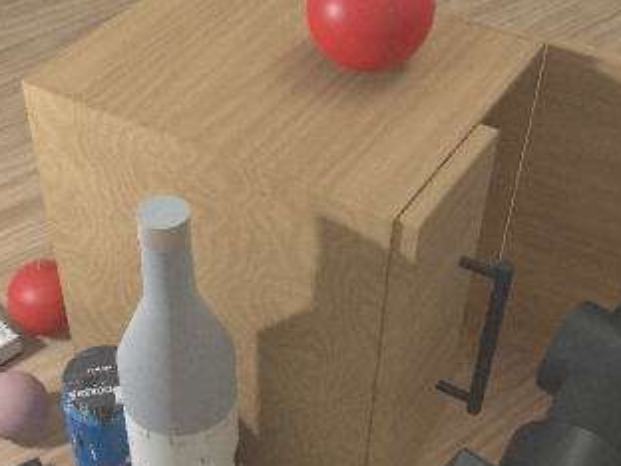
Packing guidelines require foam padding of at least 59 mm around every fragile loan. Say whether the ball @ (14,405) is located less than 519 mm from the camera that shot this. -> no
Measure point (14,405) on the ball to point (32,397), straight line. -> I get 16 mm.
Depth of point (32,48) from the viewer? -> I'd say 1276 mm.
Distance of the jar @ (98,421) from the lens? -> That's 696 mm.
